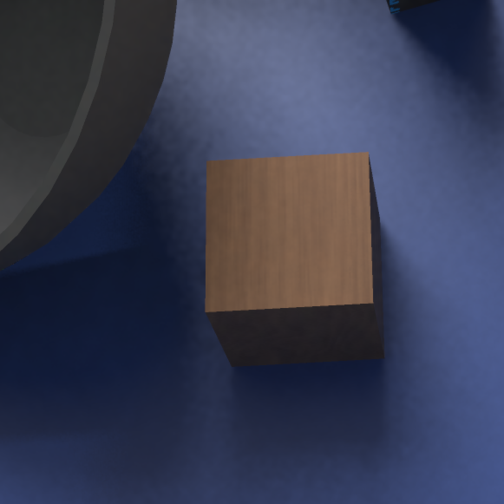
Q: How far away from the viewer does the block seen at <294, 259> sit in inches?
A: 13.9 inches.
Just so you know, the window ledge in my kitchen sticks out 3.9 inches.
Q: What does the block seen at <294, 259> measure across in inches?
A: 1.5 inches.
